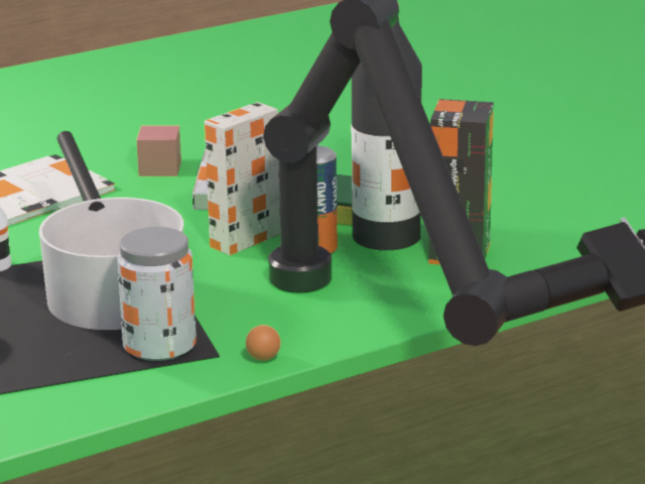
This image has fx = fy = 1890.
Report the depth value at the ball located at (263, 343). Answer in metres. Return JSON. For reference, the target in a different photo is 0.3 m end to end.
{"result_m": 2.1}

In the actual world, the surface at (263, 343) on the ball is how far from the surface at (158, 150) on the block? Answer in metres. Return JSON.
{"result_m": 0.6}

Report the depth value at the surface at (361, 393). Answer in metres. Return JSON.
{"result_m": 3.4}

